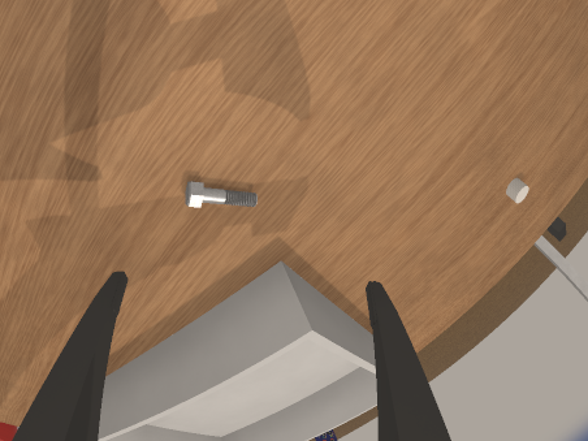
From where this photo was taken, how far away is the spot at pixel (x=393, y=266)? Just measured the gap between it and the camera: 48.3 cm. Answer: From what you told me, 48.3 cm.
